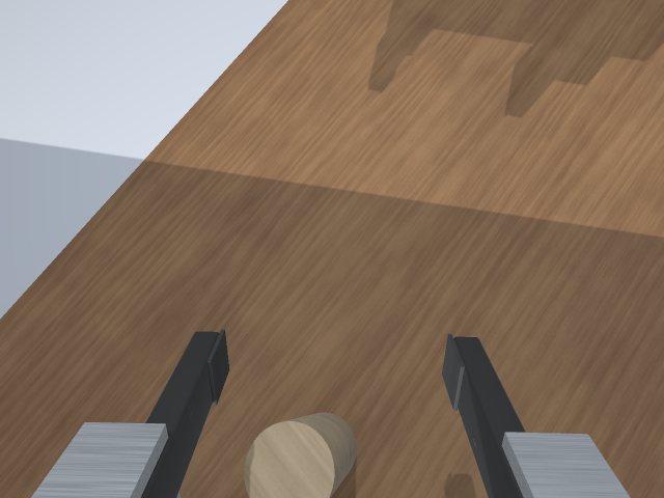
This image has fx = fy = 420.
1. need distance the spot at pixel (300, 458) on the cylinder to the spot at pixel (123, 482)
8.7cm
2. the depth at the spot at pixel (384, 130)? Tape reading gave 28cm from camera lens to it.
28cm
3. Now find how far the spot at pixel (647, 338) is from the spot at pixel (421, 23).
24.9cm
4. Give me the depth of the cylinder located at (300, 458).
15.8cm
